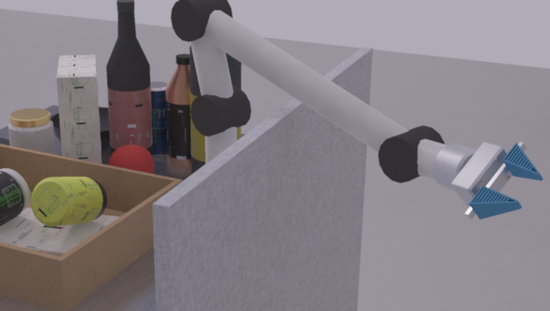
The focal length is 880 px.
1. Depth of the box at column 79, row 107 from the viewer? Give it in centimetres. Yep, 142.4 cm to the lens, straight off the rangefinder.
142.4 cm
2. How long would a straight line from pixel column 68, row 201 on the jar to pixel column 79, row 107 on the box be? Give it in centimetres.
23.2 cm
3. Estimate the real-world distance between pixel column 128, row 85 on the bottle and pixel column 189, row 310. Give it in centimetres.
59.6 cm
